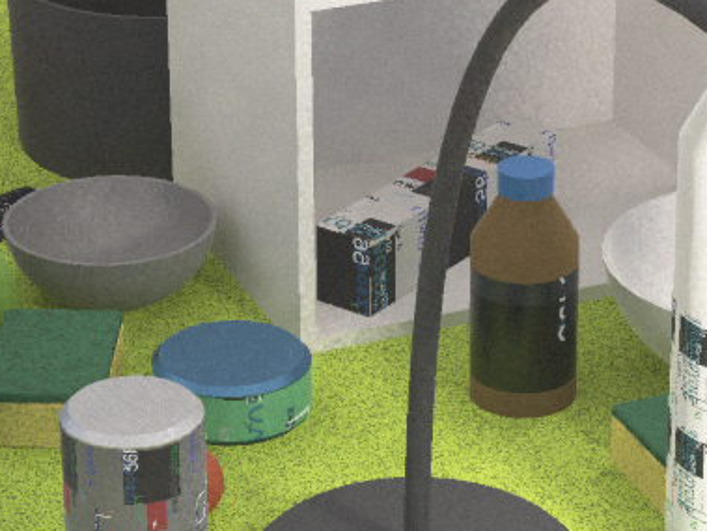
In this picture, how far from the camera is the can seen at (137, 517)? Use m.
The distance between the lens and the can seen at (137, 517) is 1.47 m.

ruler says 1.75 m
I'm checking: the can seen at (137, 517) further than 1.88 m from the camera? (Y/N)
N

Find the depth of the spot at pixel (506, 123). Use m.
The distance from the camera to the spot at pixel (506, 123) is 2.3 m.

